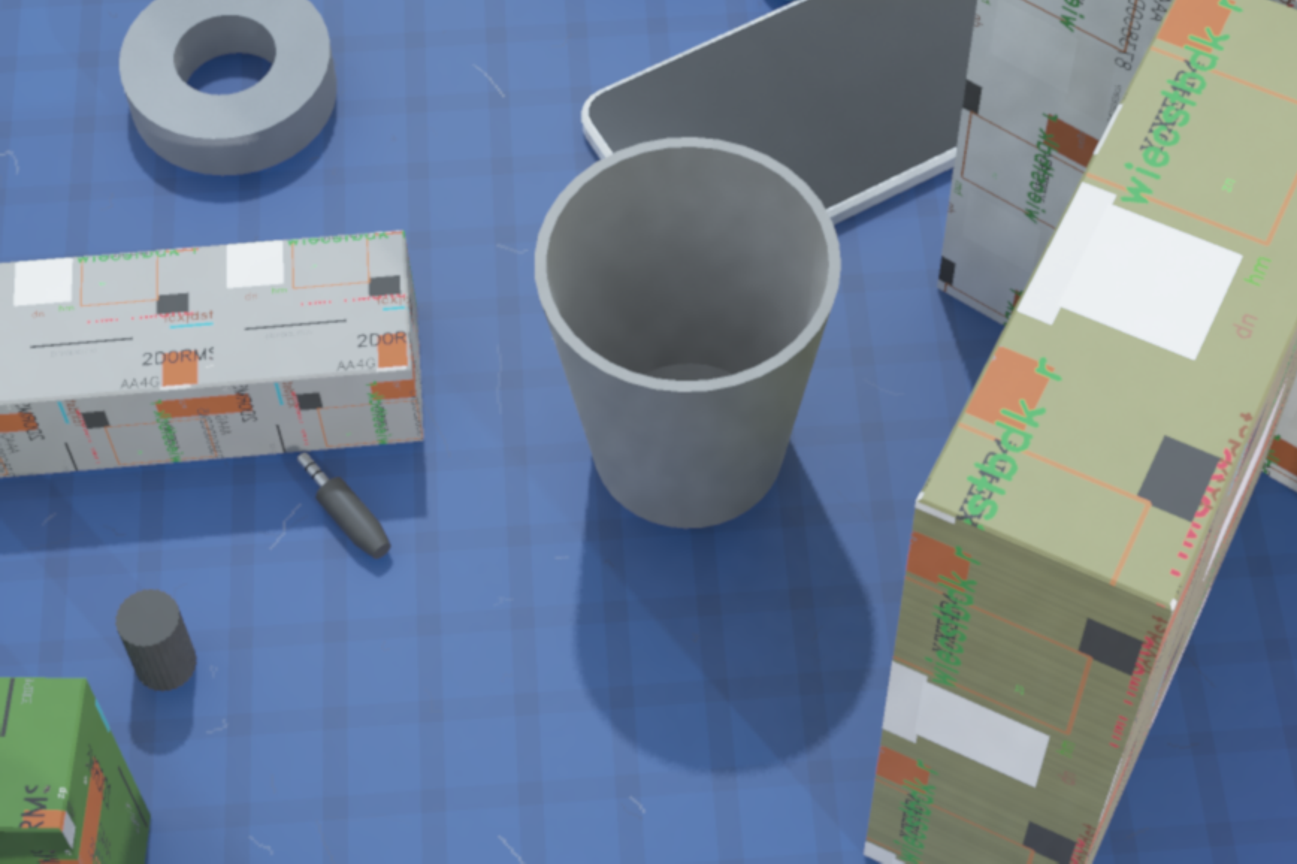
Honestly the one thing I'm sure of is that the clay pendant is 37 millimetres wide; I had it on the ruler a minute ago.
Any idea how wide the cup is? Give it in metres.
approx. 0.075 meters
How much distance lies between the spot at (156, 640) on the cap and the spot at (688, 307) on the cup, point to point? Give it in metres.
approx. 0.176 meters
